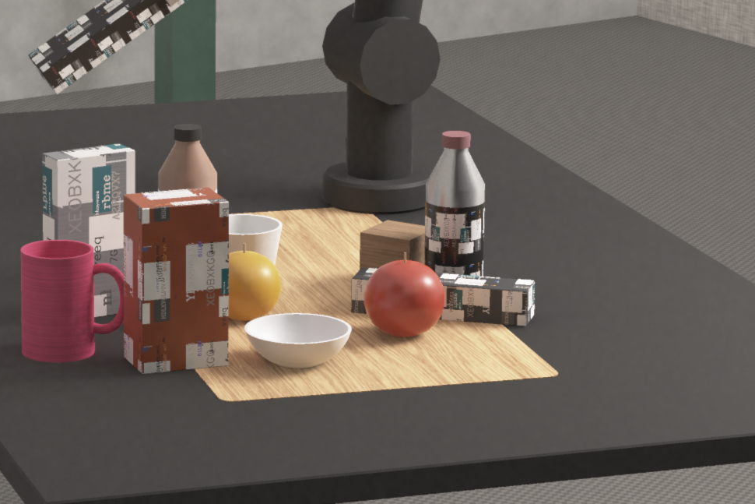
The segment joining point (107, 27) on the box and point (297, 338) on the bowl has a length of 55 cm.
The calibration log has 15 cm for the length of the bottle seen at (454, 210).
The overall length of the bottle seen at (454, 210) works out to 15 cm.
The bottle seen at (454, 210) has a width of 6 cm.
